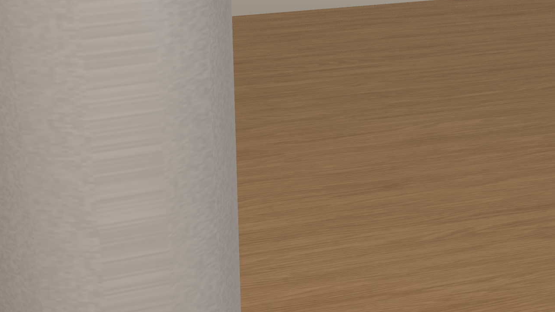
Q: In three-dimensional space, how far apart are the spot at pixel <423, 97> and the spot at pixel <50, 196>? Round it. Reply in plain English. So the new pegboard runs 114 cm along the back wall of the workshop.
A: Roughly 370 cm in a straight line.
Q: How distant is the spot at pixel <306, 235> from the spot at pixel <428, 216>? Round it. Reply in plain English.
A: My estimate is 36 cm.
